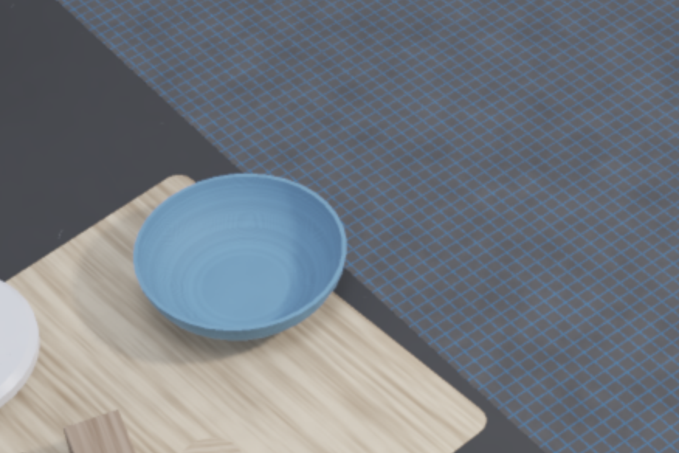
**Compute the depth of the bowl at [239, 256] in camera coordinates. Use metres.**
1.36 m

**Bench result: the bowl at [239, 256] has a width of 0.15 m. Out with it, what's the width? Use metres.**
0.15 m

